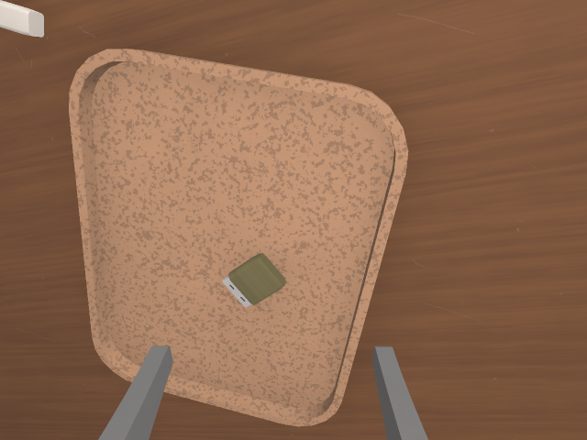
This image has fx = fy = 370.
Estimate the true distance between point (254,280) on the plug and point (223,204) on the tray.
About 2 inches.
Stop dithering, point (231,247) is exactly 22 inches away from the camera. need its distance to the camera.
22 inches.
